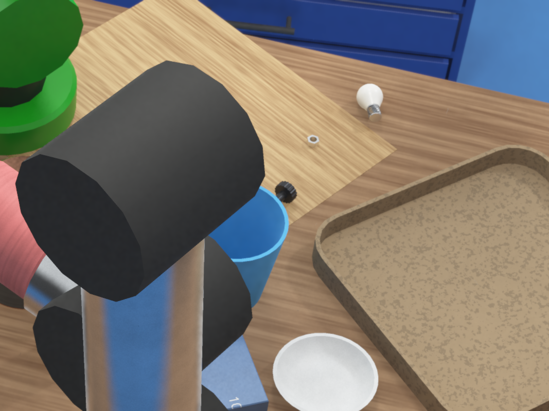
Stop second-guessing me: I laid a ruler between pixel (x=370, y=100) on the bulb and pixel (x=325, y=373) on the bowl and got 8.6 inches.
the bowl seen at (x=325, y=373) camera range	43.1 inches
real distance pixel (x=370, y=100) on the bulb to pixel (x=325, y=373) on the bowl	8.6 inches
